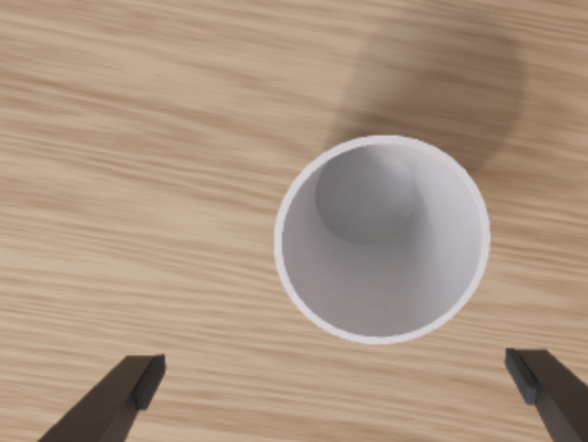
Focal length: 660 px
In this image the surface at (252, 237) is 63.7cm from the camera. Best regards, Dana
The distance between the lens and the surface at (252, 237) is 63.7cm.
